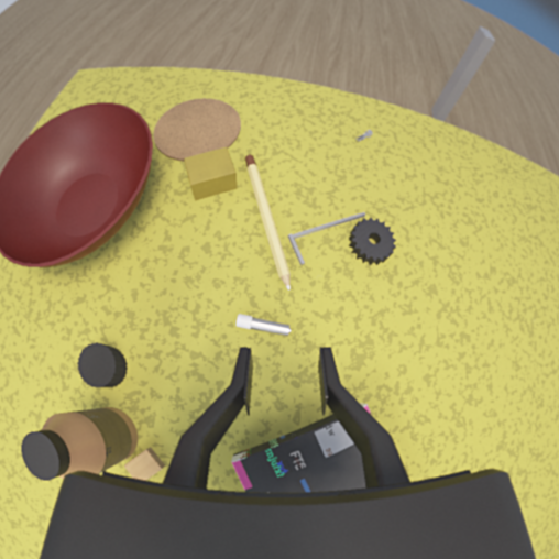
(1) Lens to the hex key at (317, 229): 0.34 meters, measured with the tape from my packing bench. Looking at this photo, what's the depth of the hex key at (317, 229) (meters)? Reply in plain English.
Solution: The hex key at (317, 229) is at a depth of 0.34 meters.
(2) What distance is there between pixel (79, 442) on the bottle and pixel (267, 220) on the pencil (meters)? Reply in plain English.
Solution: Pixel (79, 442) on the bottle and pixel (267, 220) on the pencil are 0.272 meters apart.
